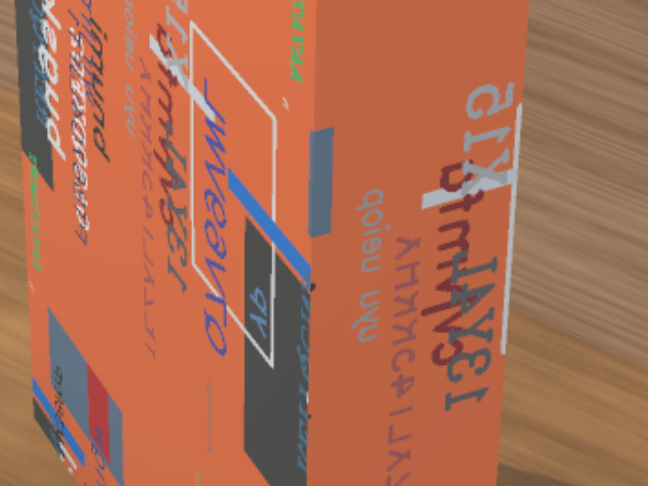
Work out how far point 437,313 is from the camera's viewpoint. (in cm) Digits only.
76
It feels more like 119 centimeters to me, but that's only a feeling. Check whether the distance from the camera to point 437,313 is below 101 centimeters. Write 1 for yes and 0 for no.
1
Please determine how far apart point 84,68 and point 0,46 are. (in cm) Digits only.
155
